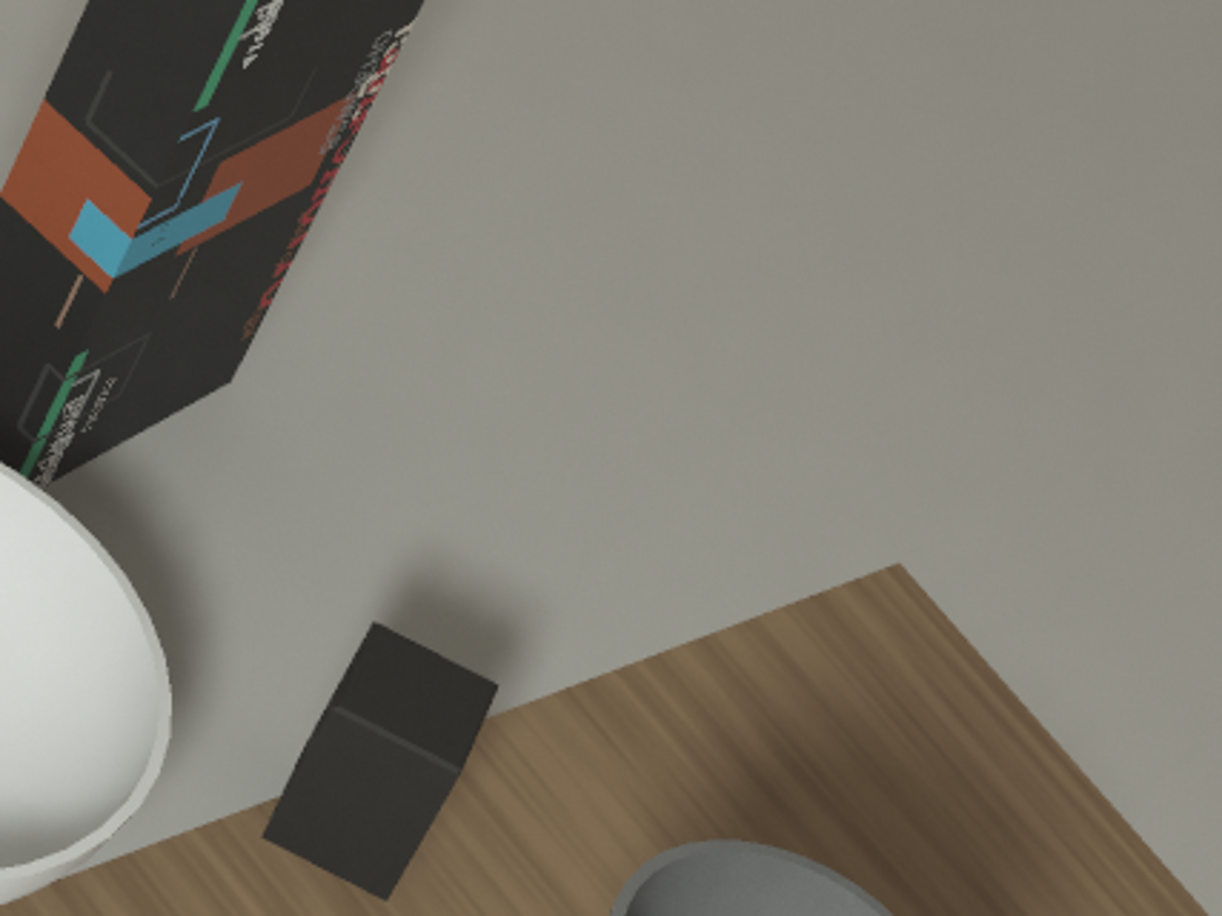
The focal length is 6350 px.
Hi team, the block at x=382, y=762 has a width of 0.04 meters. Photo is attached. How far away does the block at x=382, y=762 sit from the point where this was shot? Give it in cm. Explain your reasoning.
Actual span = 4.0 cm (given)
Edges: (316, 728), (446, 795)
Apparent span = sqrt((446 - 316)^2 + (795 - 728)^2) = 146 px
Distance = focal length * actual span / apparent span = 6350 * 4.0 / 146 = 174.0 cm
